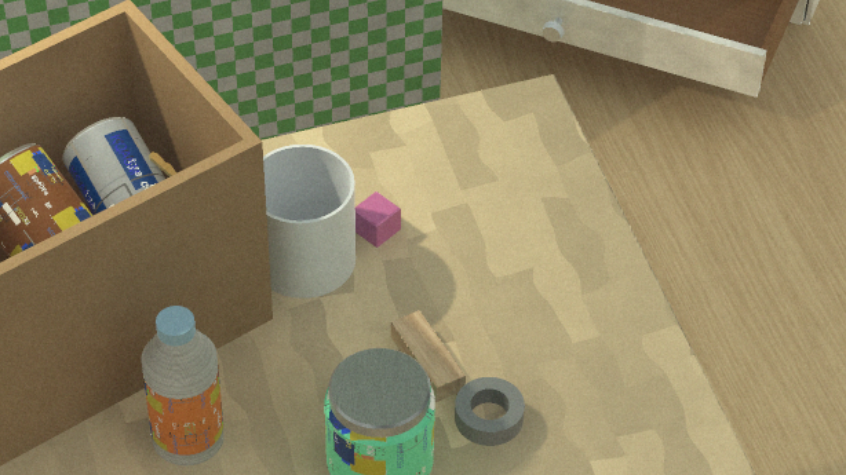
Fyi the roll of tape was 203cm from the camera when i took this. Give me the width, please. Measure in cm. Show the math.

Depth = 203.0 cm (from the question)
Endpoints: (455, 411), (522, 411)
Size in the image = 522 − 455 = 67 px
Focal length ≈ 2330 px
Physical size = depth × size in the image / focal length = 203.0 × 67 / 2330 = 5.8 cm
